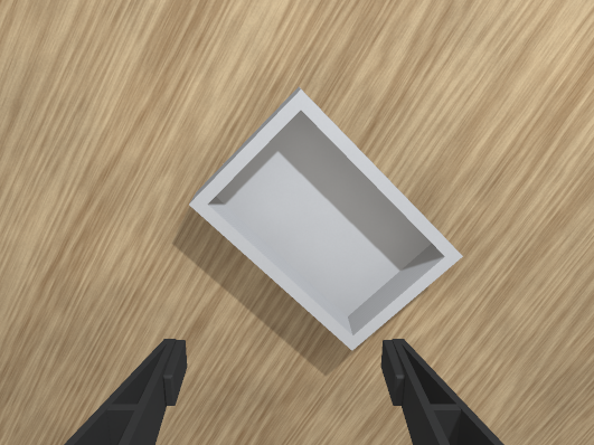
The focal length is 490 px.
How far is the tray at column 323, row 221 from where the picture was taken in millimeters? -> approx. 222 mm
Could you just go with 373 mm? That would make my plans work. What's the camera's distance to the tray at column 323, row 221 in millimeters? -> approx. 222 mm
